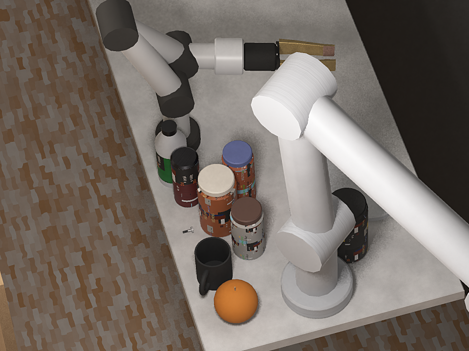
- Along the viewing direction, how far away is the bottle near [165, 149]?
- 4.72 m
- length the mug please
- 0.1 m
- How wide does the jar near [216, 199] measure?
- 0.07 m
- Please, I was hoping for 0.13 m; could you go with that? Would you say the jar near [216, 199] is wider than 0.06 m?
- yes
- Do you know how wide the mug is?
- 0.07 m
